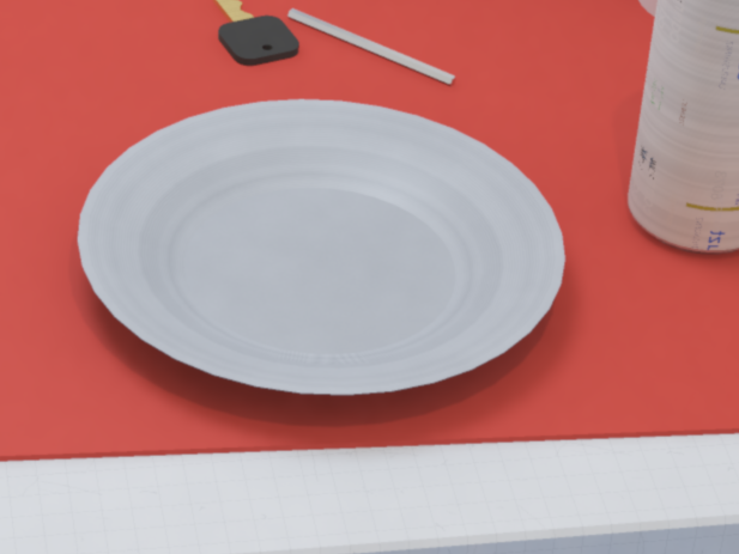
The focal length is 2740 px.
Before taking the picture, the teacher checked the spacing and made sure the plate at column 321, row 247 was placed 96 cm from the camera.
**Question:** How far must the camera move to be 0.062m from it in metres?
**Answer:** It works out to 0.898m.

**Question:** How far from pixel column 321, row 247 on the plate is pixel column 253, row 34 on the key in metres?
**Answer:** 0.139m

